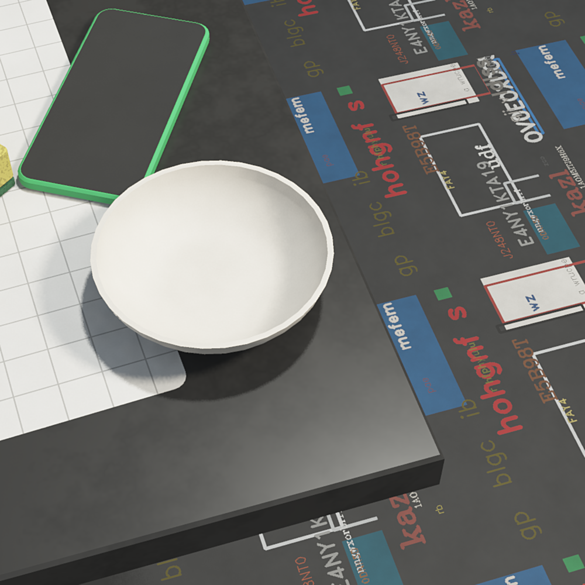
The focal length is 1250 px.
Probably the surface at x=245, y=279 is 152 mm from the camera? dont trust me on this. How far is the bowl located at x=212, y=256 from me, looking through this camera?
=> Looks like 688 mm.
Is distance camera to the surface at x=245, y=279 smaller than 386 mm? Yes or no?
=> no
